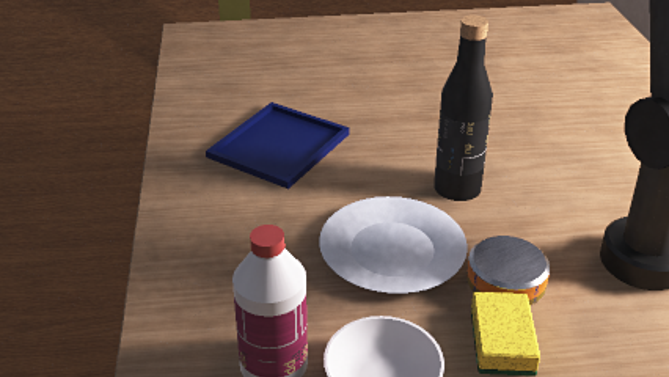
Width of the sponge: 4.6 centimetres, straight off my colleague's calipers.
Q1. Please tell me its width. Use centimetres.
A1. 4.6 centimetres

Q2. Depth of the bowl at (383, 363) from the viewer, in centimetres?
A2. 62 centimetres

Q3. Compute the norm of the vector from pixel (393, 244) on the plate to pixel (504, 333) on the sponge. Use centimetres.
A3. 14.7 centimetres

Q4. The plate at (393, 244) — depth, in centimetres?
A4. 73.6 centimetres

